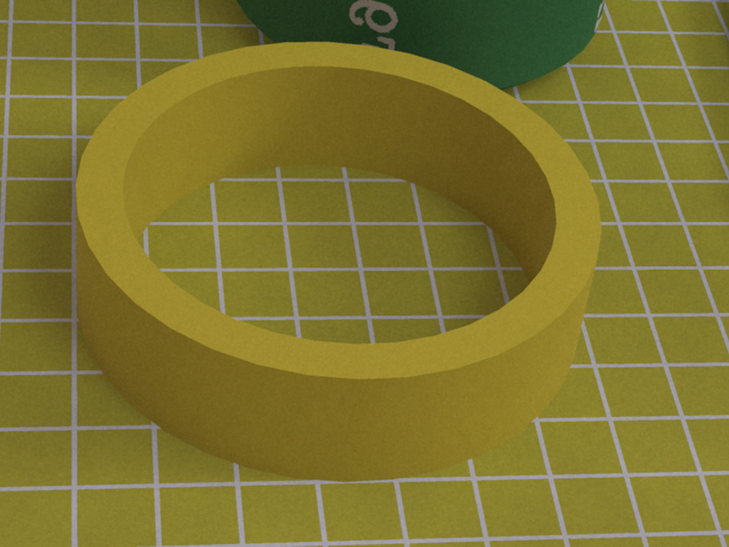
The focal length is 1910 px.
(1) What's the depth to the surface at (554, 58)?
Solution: about 15.6 in
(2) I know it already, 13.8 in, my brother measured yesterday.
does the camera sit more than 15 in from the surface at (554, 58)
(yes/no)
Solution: no
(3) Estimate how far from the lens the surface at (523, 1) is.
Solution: about 13.2 in
